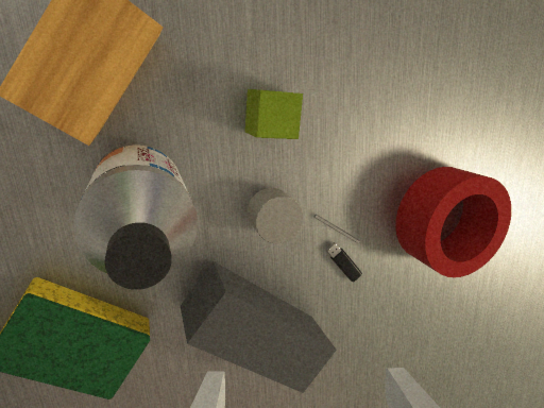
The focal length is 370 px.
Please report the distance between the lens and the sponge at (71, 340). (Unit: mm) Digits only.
301

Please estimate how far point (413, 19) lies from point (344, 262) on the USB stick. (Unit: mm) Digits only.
248

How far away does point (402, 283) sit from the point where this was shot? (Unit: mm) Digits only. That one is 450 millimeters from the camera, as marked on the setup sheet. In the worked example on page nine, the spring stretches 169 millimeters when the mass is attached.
450

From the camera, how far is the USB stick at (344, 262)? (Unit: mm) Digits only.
401

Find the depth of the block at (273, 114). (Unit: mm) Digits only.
297

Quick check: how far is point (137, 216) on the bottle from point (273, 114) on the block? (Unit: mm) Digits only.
149

